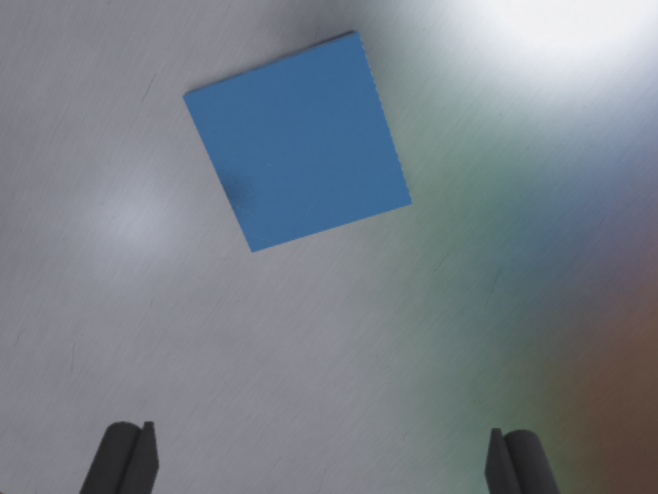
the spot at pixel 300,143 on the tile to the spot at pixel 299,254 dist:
6 centimetres.
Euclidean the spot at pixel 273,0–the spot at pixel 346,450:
24 centimetres.
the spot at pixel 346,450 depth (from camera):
38 centimetres.
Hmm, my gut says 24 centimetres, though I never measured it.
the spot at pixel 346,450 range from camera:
38 centimetres.
